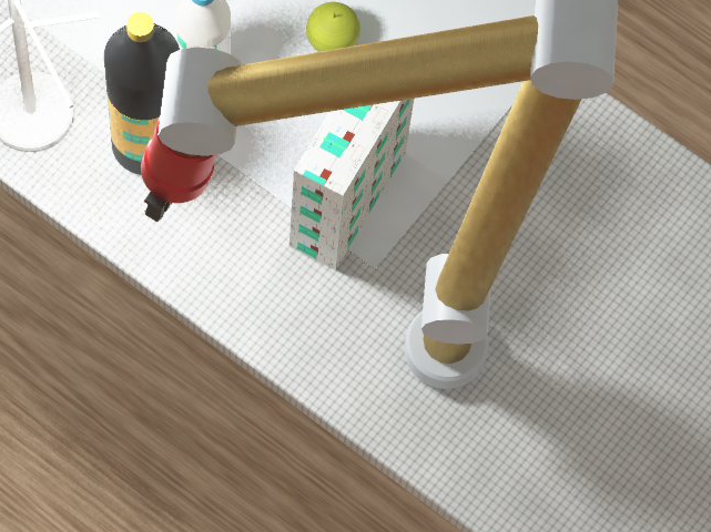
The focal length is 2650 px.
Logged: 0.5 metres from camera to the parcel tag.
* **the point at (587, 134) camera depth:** 3.3 metres
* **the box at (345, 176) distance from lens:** 3 metres
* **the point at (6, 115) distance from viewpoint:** 3.2 metres
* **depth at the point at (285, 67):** 2.5 metres
